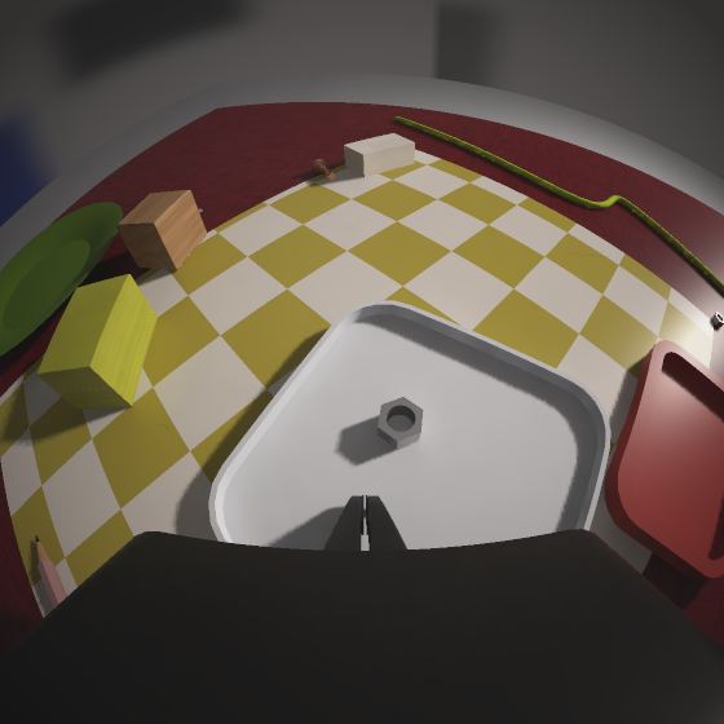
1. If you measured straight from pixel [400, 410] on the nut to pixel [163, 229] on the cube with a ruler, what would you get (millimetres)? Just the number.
173
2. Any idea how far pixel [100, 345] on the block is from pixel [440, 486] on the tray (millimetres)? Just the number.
154
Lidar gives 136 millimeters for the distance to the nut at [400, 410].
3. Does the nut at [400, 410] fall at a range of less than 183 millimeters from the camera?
yes
